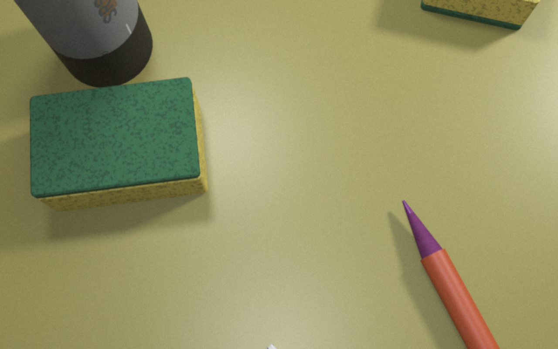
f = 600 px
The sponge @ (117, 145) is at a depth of 334 millimetres.
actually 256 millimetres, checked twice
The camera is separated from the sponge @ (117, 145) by 256 millimetres.
